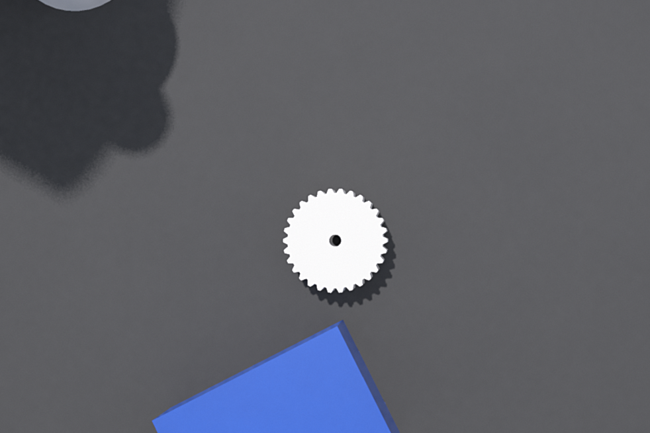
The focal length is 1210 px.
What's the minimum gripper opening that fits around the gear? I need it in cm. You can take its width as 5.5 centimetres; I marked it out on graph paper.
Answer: According to the information above, 5.5 centimetres.
